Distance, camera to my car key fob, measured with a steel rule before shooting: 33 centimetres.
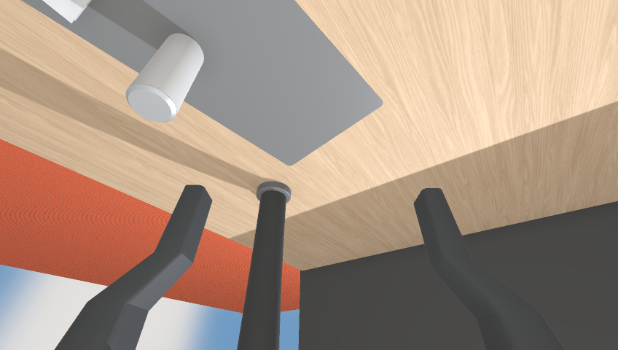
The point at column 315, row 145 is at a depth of 53 centimetres.
